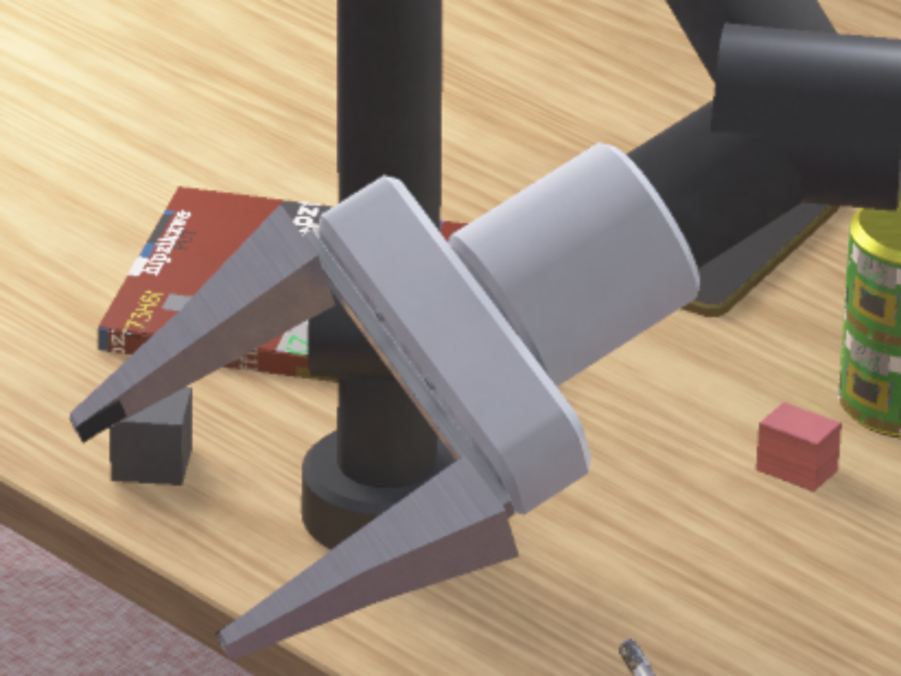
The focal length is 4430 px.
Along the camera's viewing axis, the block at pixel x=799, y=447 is 223 cm out.
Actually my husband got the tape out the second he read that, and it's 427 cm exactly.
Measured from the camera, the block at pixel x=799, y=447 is 427 cm away.
